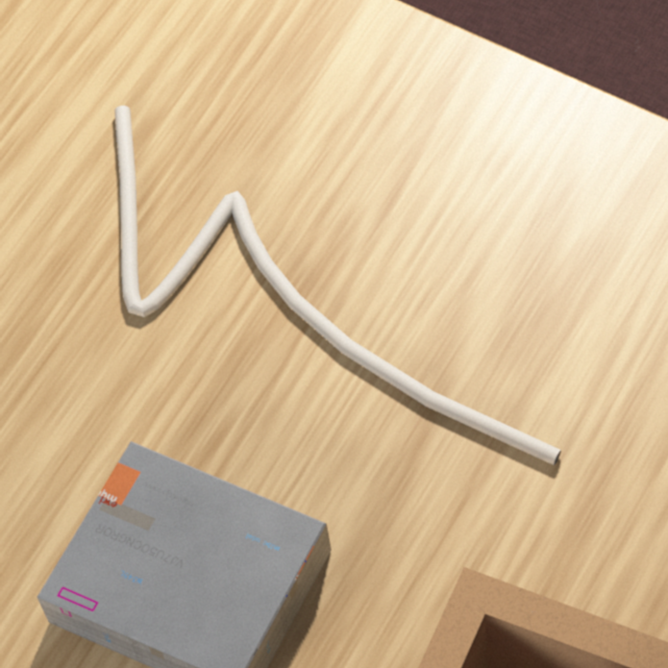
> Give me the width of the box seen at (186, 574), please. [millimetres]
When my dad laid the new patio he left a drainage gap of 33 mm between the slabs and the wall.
~90 mm.
